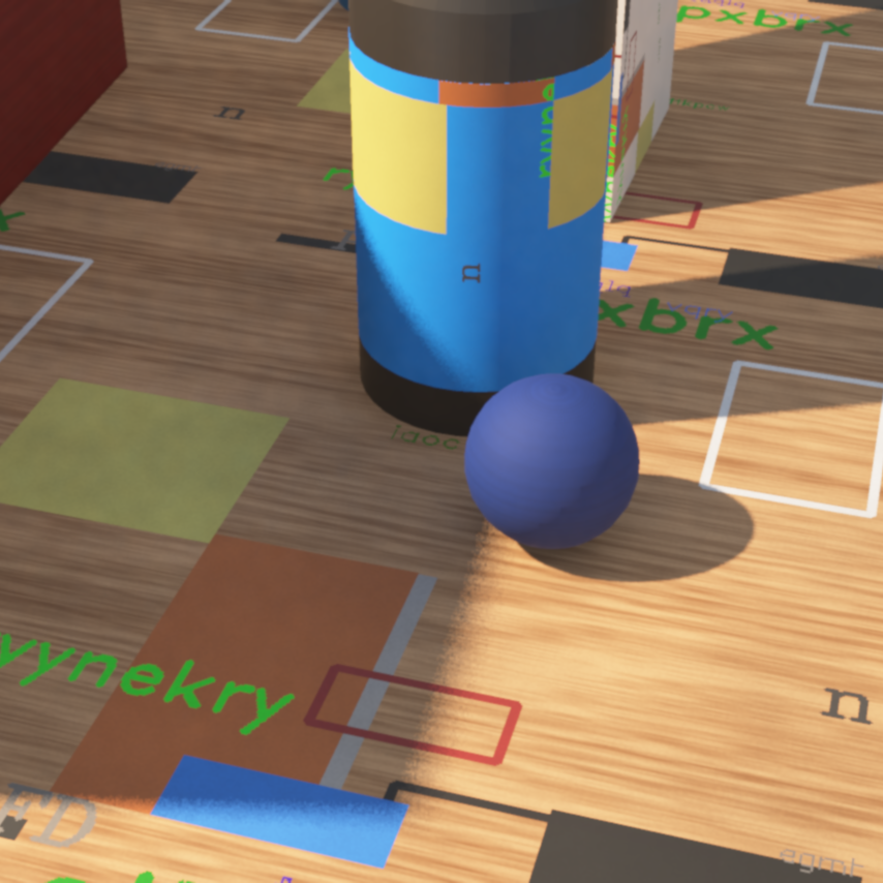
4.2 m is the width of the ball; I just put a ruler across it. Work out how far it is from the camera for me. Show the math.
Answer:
4.2 m can't be right, so I'll go by the picture.
Real size: about 4.2 cm
Endpoints: (490, 399), (613, 523)
Apparent size = sqrt((613 - 490)^2 + (523 - 399)^2) = 175 px
Focal length: about 1680 px
Depth = focal length * real size / apparent size = 1680 * 4.2 / 175 = 40.3 cm
